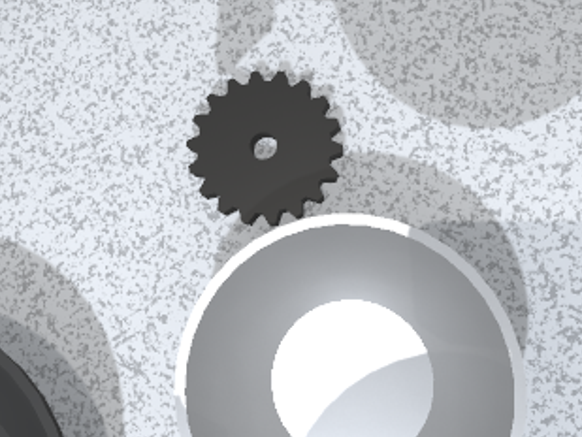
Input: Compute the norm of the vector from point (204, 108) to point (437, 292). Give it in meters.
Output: 0.097
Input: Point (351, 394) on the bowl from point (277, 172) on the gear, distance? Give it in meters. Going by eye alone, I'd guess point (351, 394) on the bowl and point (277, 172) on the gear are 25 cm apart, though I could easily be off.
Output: 0.071
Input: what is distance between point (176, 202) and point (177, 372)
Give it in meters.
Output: 0.062
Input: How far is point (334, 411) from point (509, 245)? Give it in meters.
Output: 0.073
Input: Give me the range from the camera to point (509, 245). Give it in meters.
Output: 0.257
